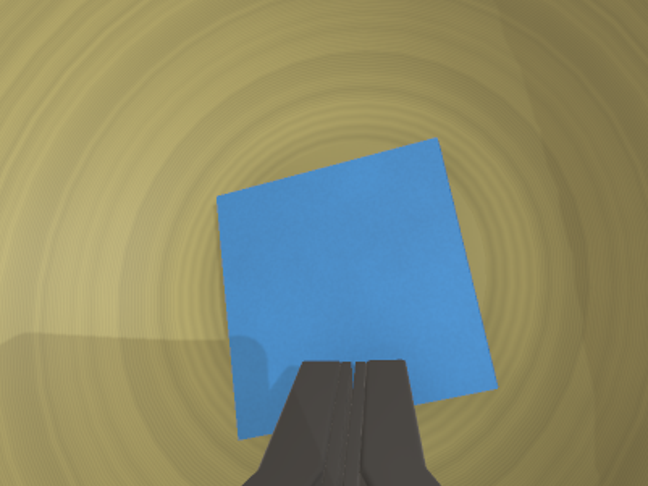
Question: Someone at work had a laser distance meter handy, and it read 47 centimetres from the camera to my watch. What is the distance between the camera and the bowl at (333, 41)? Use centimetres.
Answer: about 12.9 centimetres

